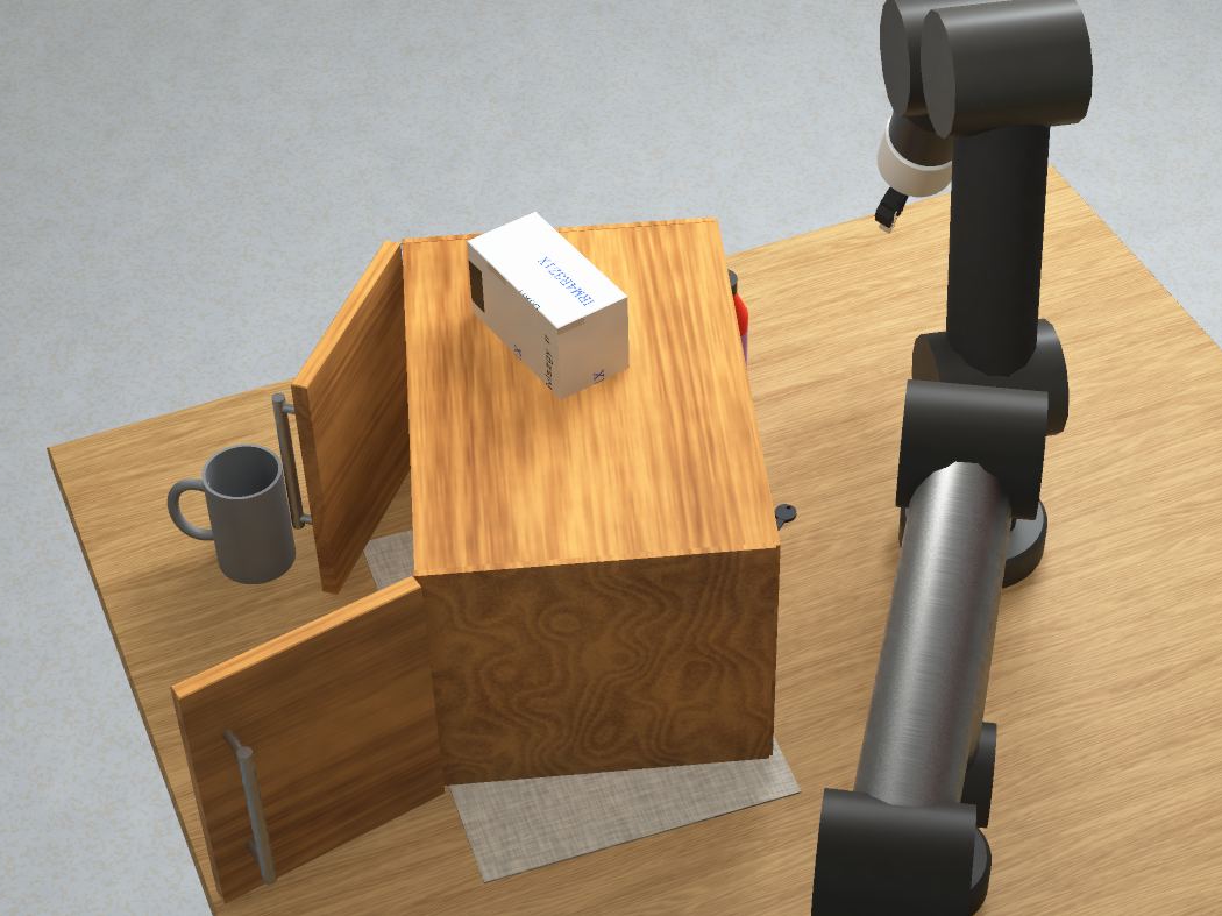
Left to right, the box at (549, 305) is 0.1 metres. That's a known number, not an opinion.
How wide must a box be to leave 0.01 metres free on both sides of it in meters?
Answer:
0.12 metres
